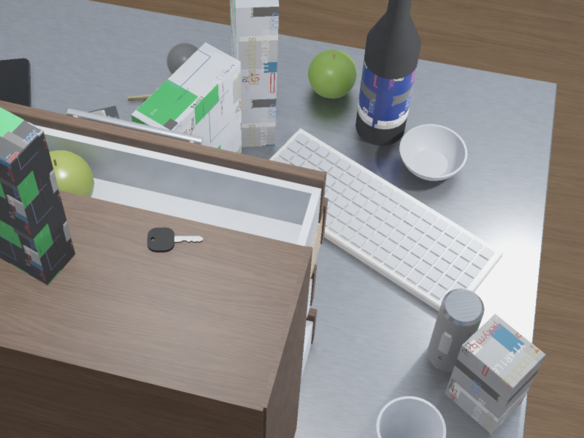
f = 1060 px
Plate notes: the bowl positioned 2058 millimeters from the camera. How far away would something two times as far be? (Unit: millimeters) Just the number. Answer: 4116
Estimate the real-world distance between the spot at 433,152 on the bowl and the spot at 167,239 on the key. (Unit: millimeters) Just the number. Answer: 905
